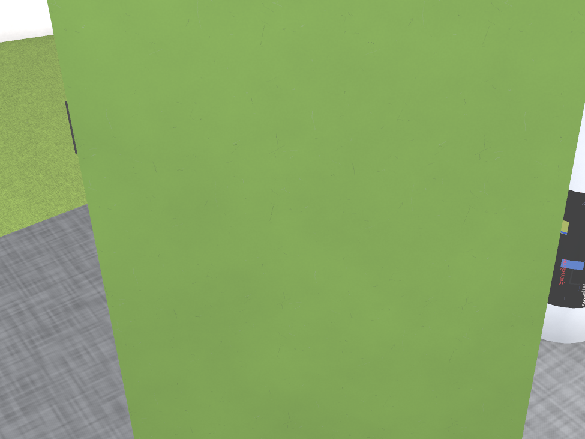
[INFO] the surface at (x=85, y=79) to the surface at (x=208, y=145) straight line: 5.7 centimeters
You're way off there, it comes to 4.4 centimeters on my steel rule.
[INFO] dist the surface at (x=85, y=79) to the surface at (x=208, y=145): 4.4 centimeters
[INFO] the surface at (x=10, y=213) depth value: 180.8 centimeters
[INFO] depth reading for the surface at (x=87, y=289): 64.6 centimeters
